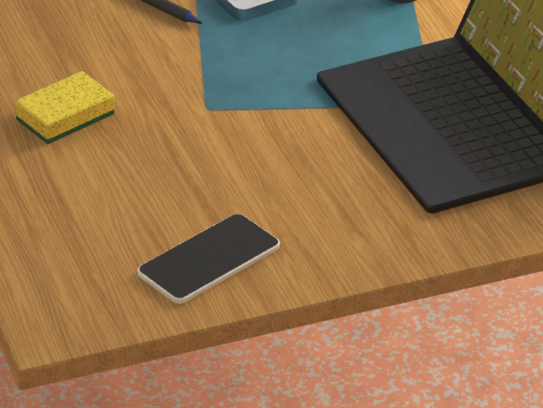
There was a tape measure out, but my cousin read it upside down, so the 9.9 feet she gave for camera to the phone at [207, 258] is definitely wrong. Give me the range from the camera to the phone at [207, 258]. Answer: Estimated at 9.6 feet.
